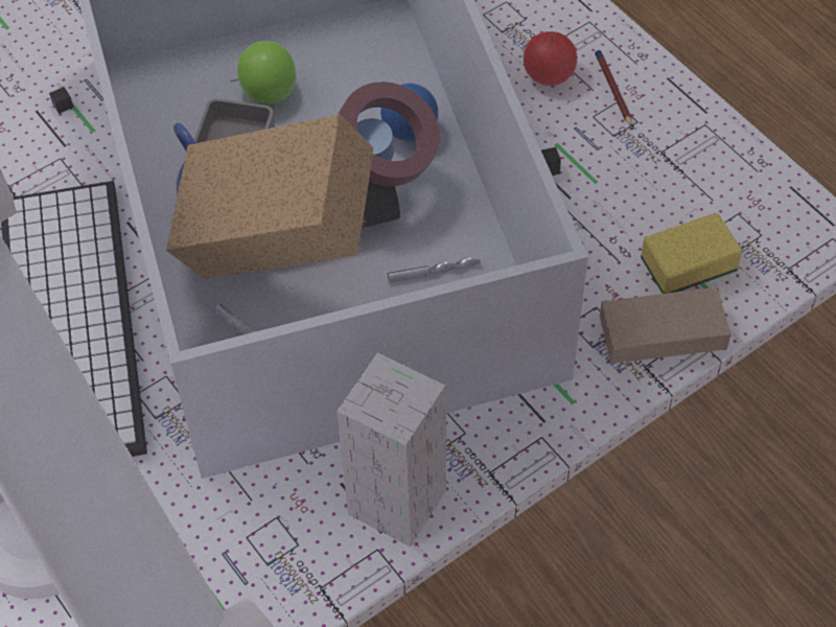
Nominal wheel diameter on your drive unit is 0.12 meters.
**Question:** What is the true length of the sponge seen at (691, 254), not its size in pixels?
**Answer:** 0.1 meters.

